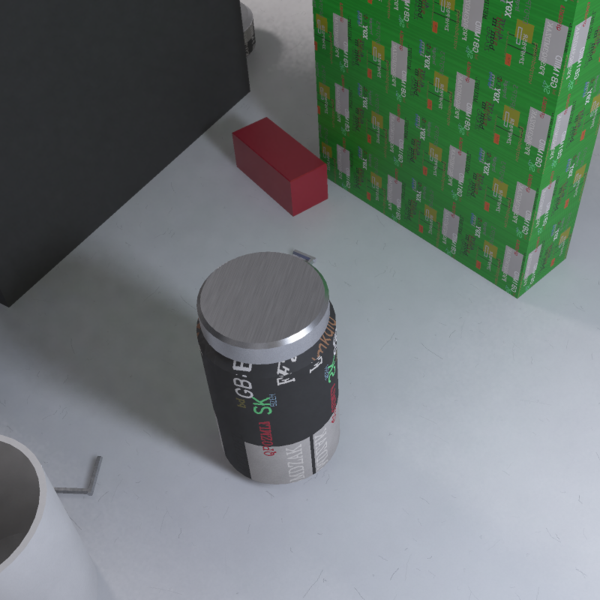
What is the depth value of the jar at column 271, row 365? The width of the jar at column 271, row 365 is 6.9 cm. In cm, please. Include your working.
Actual span = 6.9 cm, as given
Edge pixels: (204, 370), (336, 365)
Span in the image = √((336 − 204)² + (370 − 365)²) = 132 px
Focal length ≈ 820 px
Depth = focal length × actual span ÷ span in the image = 820 × 6.9 ÷ 132 = 42.9 cm
